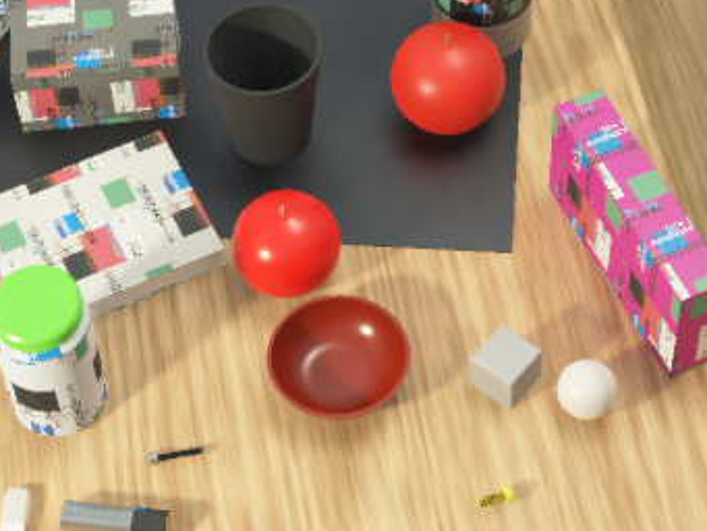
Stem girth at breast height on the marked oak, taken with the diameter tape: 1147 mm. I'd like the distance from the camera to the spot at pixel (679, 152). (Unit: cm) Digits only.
259

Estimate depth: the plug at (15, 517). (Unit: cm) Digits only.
147

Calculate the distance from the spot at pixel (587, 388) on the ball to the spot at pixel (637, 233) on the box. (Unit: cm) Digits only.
11

